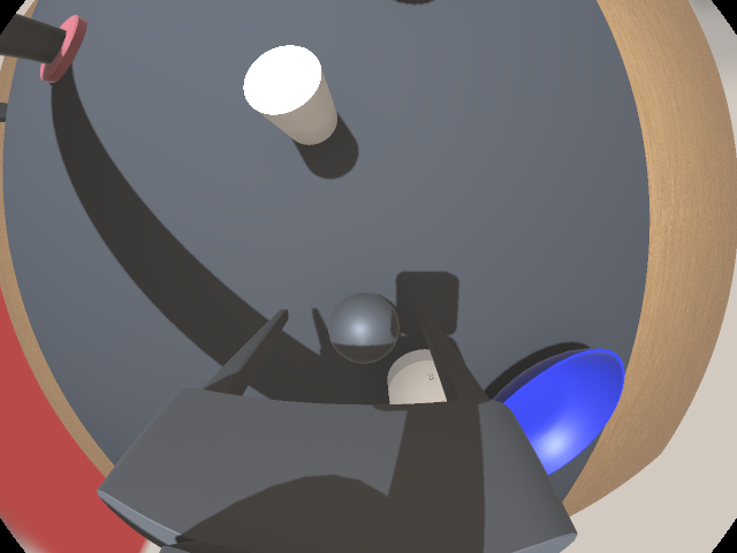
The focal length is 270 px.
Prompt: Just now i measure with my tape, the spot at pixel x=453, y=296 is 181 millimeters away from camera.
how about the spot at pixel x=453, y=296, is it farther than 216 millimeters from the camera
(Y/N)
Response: N.

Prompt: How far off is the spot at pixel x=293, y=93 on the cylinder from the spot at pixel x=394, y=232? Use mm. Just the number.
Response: 103

